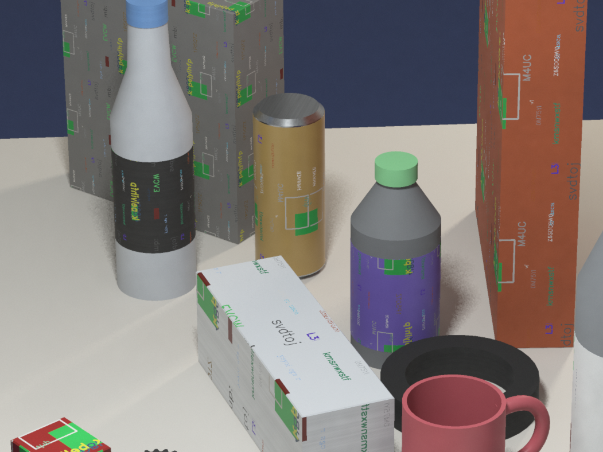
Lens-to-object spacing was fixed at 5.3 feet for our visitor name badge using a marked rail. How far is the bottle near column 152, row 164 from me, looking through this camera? about 6.8 feet
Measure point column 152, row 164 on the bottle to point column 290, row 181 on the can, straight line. about 0.3 feet
